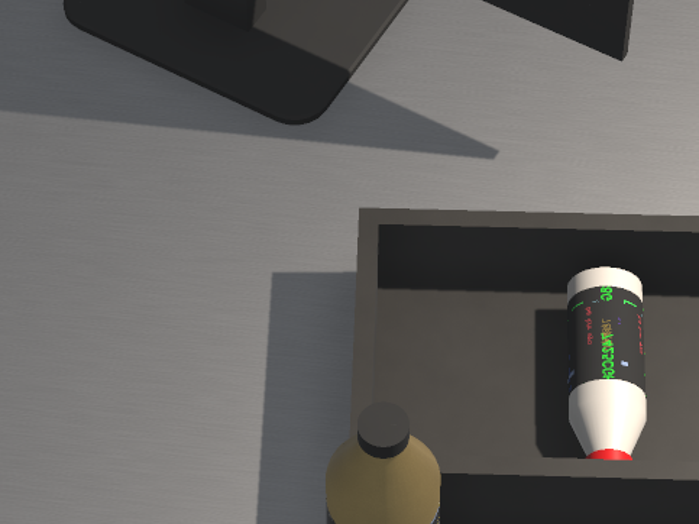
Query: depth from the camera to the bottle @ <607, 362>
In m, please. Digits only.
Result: 1.73
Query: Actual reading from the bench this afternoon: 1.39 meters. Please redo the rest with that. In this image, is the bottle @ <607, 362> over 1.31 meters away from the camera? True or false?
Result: True
